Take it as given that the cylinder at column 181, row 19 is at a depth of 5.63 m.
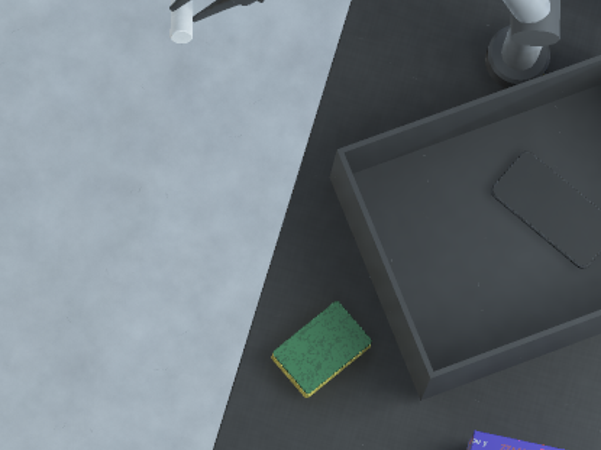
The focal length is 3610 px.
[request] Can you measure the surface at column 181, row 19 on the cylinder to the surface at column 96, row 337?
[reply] 1.16 m.
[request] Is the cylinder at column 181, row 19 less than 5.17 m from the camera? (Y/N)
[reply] N.
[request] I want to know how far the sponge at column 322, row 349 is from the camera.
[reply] 5.63 m.
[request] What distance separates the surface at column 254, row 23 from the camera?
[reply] 6.83 m.
